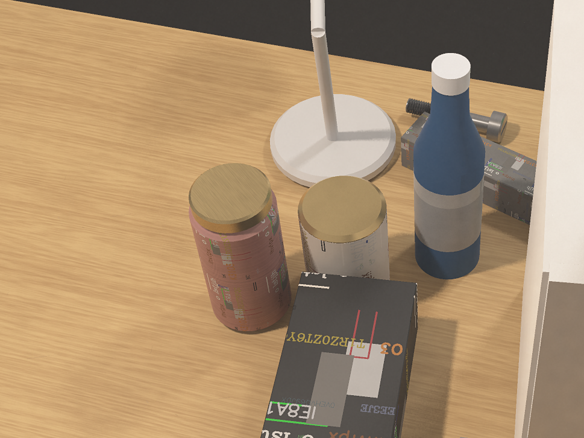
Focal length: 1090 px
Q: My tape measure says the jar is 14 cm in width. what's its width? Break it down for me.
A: Real size ≈ 14.0 cm (as stated)
Answer: 14.0 cm
